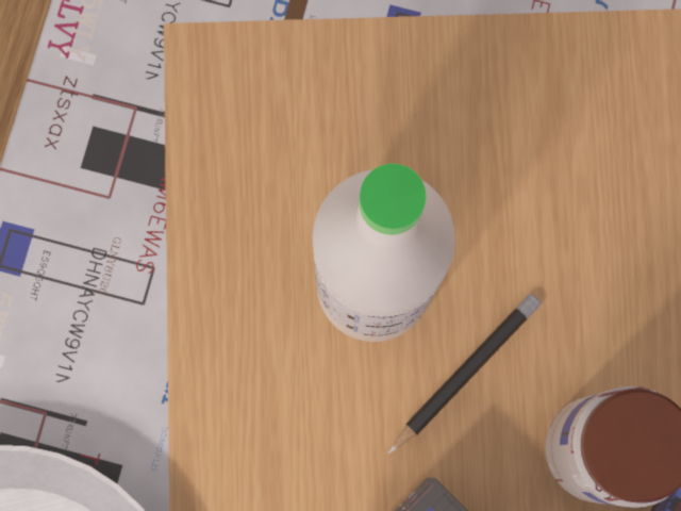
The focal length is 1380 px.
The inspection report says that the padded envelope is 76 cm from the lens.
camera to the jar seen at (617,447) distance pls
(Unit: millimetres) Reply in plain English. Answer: The z-distance from the camera to the jar seen at (617,447) is 770 millimeters.
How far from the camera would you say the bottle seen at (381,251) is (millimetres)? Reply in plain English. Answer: The depth of the bottle seen at (381,251) is 678 millimeters.
